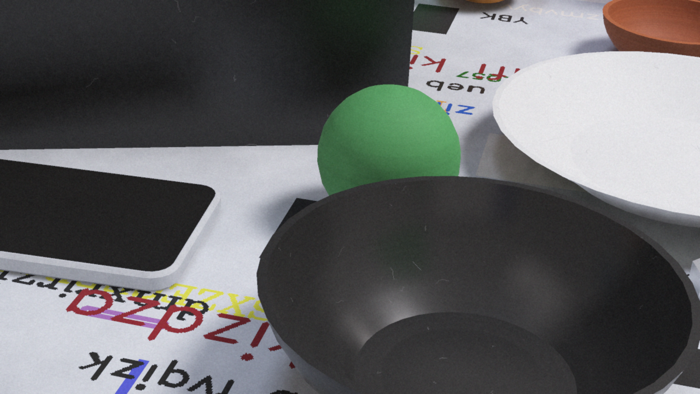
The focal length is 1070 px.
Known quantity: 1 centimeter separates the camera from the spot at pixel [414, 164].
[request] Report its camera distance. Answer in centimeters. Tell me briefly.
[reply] It looks closer to 39.6 centimeters, so I'd double-check that 1 centimeter.
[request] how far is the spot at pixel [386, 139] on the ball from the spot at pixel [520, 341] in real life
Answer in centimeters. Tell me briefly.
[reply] I'd say 9 centimeters.
